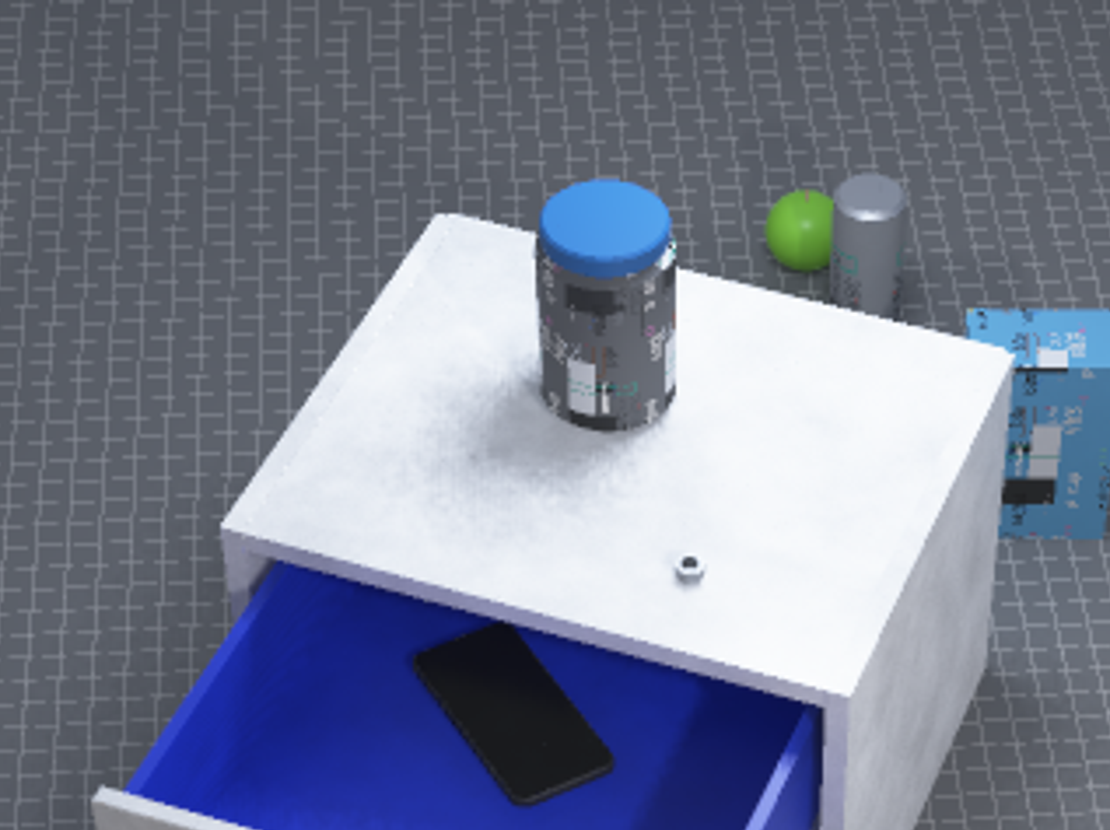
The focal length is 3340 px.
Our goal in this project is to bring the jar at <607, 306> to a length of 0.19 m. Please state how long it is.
I'd put the jar at <607, 306> at 0.14 m.
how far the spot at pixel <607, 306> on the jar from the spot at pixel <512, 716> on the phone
That's roughly 0.25 m.
